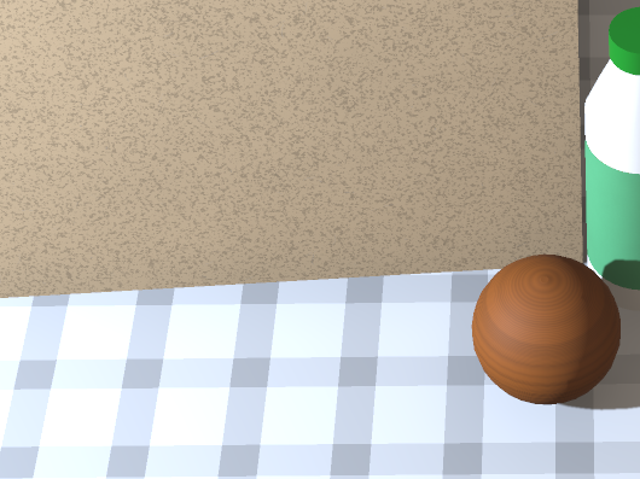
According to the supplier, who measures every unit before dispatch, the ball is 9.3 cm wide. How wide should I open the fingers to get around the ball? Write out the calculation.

True size: about 9.3 cm (from the question)
Answer: 9.3 cm
